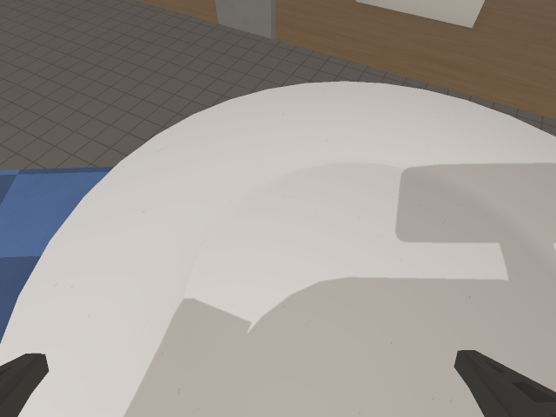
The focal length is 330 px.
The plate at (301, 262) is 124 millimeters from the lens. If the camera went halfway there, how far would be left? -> It works out to 62 millimeters.
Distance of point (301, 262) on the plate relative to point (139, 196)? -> I get 69 millimeters.
